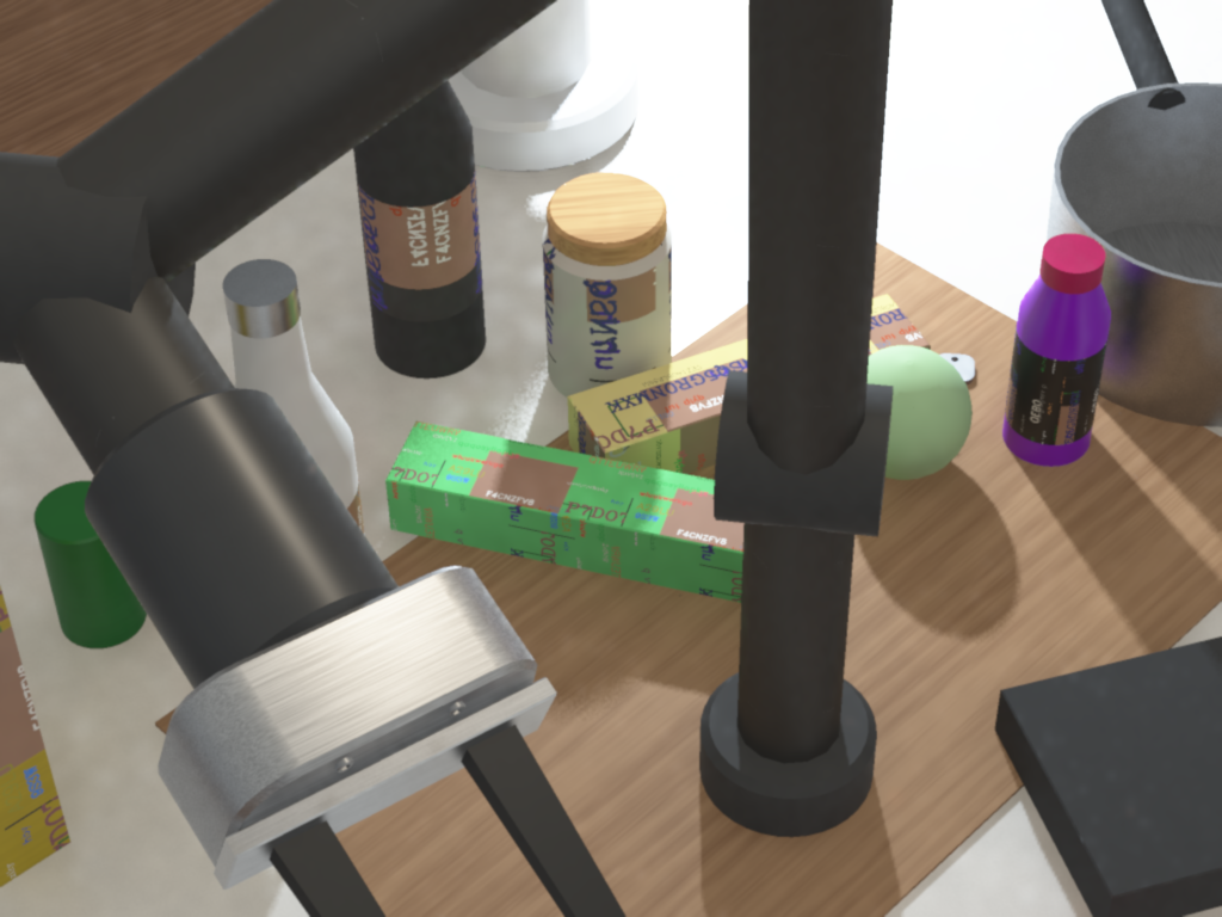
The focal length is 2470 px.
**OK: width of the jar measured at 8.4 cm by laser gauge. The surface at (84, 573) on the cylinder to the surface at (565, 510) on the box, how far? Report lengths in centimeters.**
30 cm

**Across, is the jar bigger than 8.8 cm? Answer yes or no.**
no

